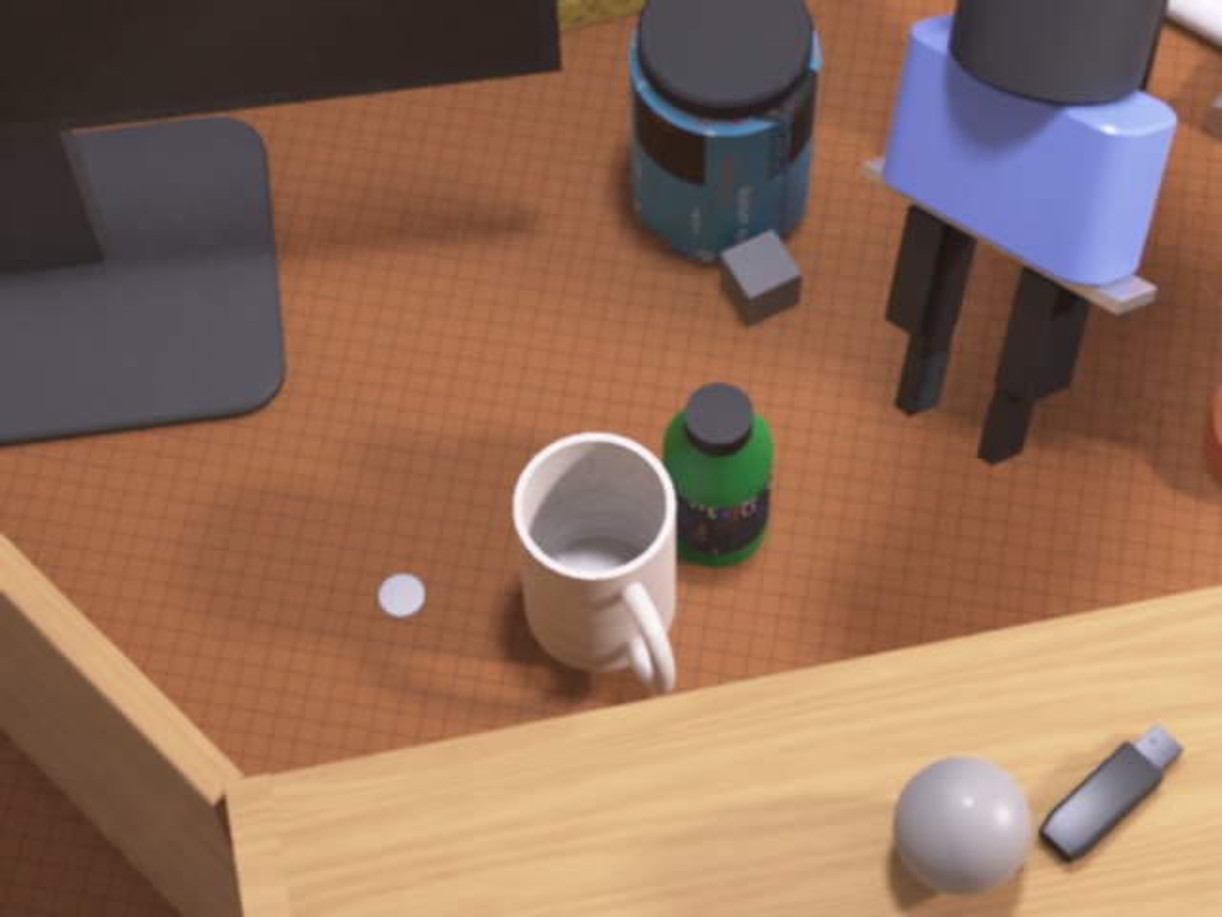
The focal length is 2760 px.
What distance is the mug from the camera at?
127.2 centimeters.

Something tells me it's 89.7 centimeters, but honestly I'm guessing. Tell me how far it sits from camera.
127.2 centimeters.

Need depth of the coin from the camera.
127.2 centimeters.

